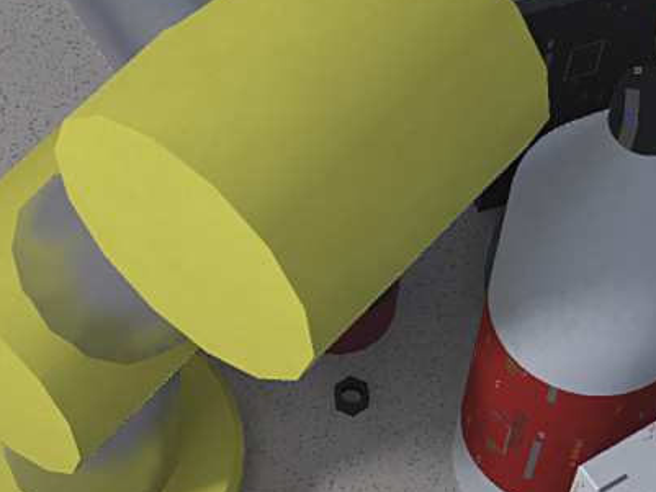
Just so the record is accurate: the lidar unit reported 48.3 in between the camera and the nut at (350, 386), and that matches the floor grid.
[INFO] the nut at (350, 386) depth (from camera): 48.3 in
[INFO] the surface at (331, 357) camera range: 48.8 in
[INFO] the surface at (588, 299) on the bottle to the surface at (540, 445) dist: 5.5 in
